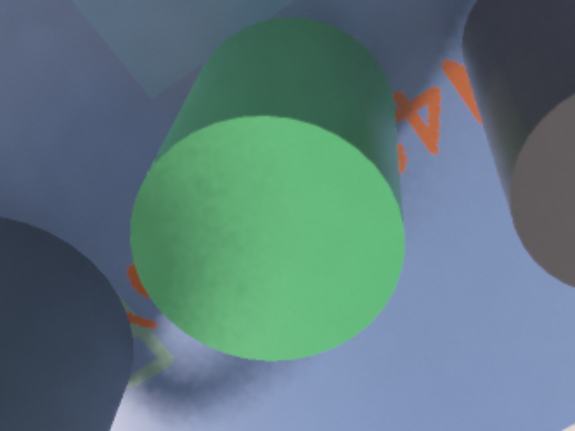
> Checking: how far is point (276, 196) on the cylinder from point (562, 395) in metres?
0.122
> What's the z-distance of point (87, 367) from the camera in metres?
0.215
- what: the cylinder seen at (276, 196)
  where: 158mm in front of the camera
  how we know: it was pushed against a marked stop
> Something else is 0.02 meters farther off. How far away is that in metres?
0.178
